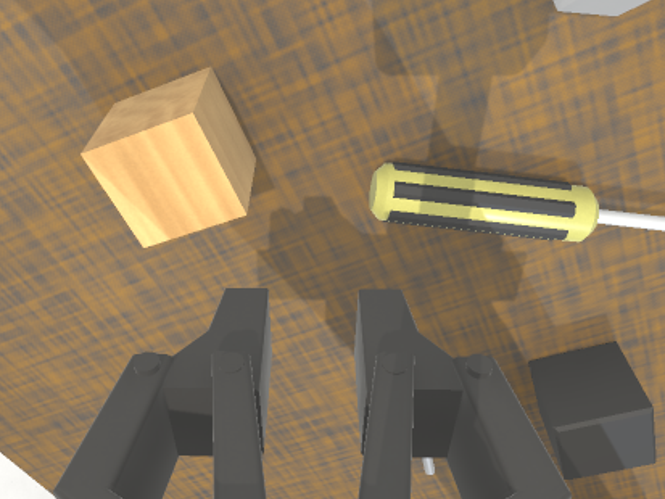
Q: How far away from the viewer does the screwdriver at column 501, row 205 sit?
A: 19 centimeters.
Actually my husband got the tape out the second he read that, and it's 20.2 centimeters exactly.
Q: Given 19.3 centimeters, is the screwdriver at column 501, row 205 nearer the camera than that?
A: No.
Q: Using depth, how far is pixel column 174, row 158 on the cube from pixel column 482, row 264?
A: 13.1 centimeters.
